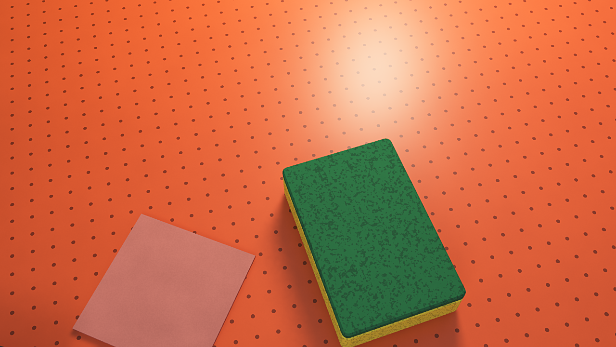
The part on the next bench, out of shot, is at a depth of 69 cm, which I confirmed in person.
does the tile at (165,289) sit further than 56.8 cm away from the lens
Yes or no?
No

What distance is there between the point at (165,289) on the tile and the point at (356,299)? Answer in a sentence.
A string stretched from the point at (165,289) on the tile to the point at (356,299) would measure 11.4 cm.

